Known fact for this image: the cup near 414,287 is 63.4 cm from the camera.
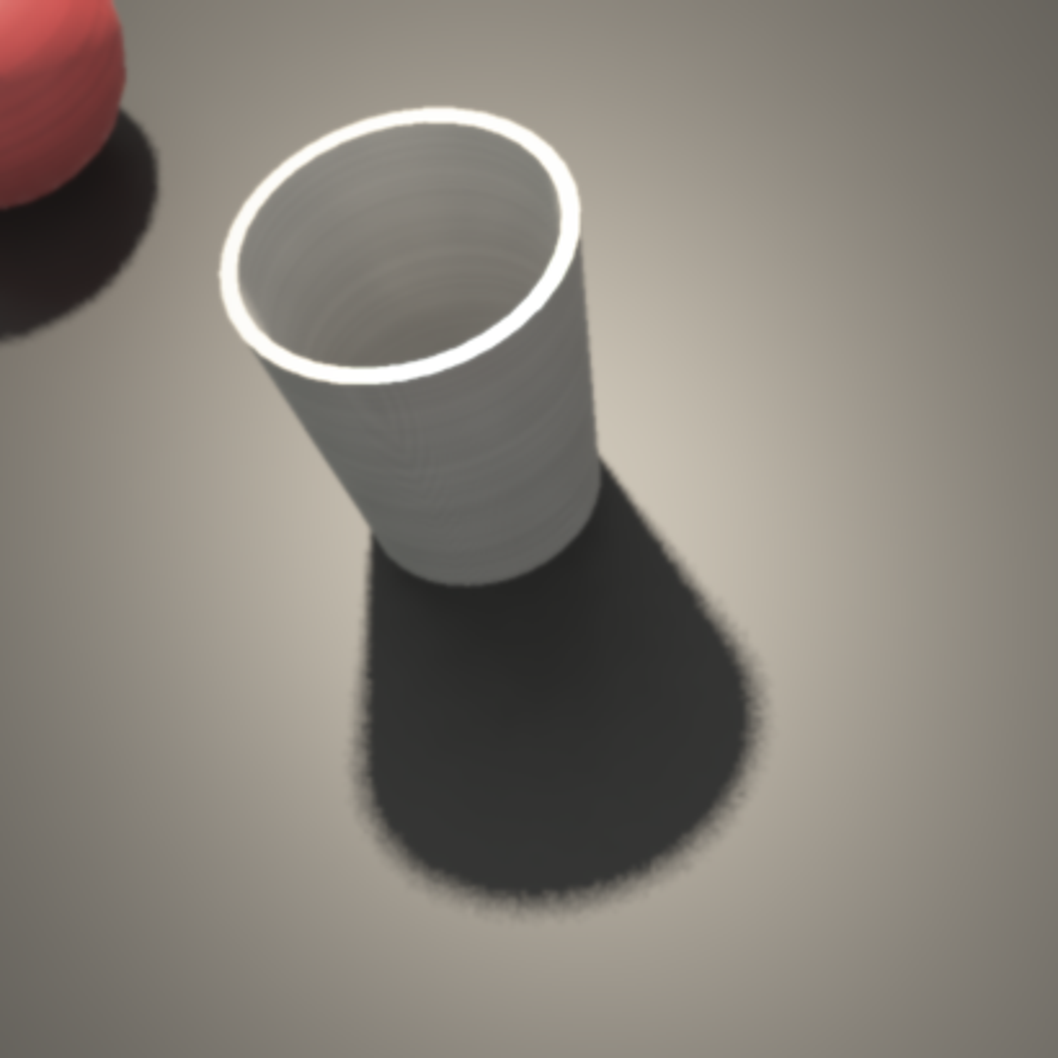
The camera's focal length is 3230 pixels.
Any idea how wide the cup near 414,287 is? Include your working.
Depth: about 63.4 cm (your figure)
Opposite edges: (308, 431), (583, 252)
Size in pixels = sqrt((583 - 308)^2 + (431 - 252)^2) = 328 px
Actual size = depth * size in pixels / focal length = 63.4 * 328 / 3230 = 6.4 cm
